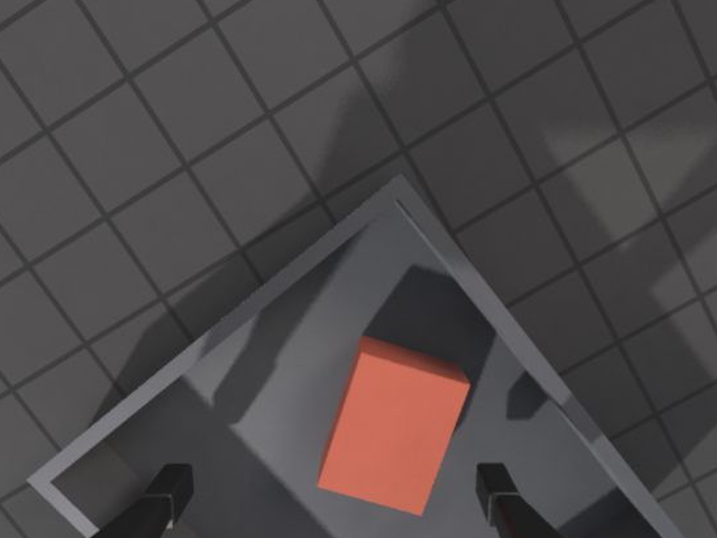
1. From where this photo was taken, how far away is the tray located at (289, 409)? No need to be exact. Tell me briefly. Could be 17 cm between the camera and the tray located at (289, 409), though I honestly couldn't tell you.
Roughly 16 cm.
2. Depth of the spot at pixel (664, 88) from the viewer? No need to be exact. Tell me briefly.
Looks like 14 cm.
